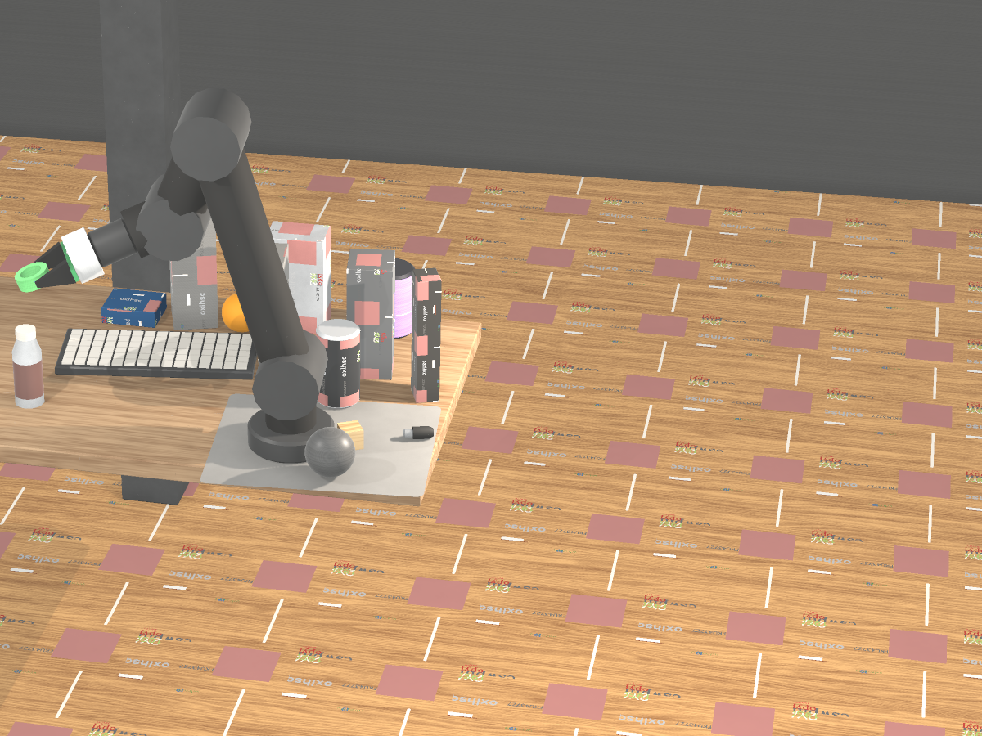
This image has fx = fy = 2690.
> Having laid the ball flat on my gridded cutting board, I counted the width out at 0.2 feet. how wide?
0.2 feet
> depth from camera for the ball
roughly 10.9 feet
